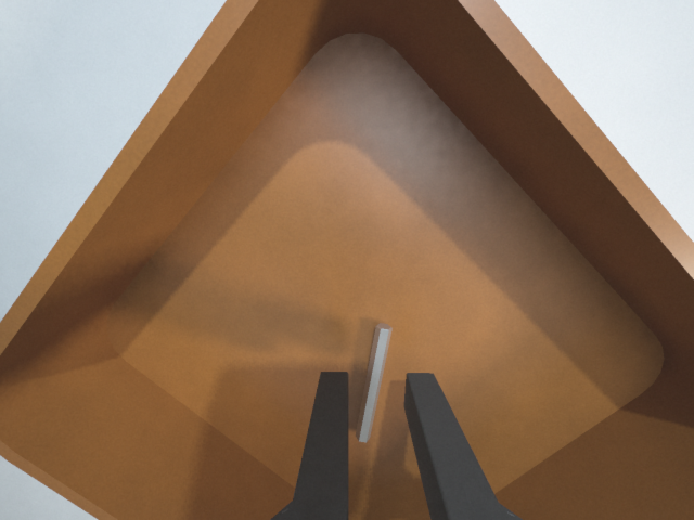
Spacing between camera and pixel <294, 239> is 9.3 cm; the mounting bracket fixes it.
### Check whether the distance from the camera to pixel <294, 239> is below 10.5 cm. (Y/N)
Y

